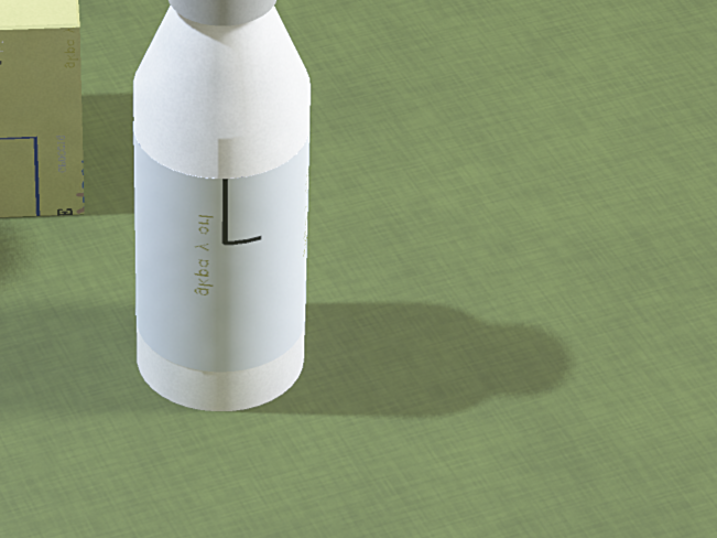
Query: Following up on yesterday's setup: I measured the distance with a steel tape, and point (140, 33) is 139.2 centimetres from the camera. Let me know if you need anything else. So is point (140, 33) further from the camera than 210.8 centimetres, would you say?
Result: No.
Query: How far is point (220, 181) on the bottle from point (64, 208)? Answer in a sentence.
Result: The straight-line distance between point (220, 181) on the bottle and point (64, 208) is 15.3 centimetres.
